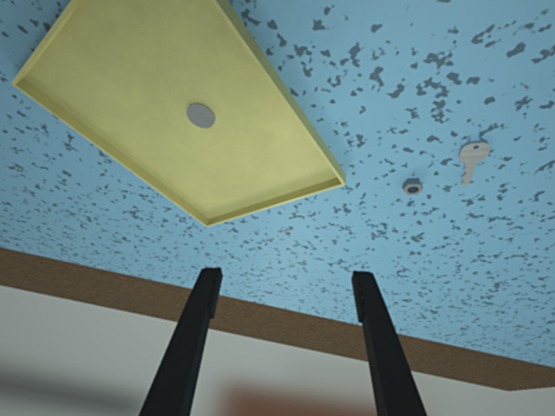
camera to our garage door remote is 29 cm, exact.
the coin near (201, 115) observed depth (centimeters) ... 26.5
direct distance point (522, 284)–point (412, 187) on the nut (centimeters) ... 27.6
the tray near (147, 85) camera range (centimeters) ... 25.2
